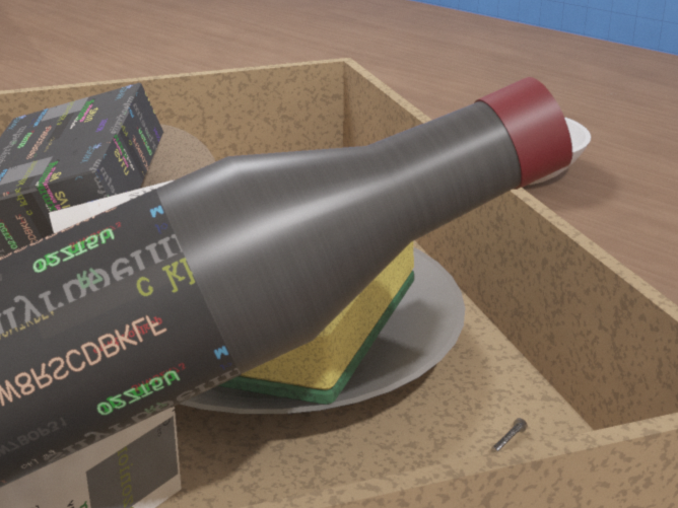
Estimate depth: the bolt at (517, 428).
39 cm from the camera.
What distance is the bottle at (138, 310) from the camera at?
The camera is 24.9 cm from the bottle at (138, 310).
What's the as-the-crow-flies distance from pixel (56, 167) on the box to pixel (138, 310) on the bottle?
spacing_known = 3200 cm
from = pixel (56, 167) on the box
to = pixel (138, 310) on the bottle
About 17.7 cm, going by the photo. Is 3200 cm a typo?
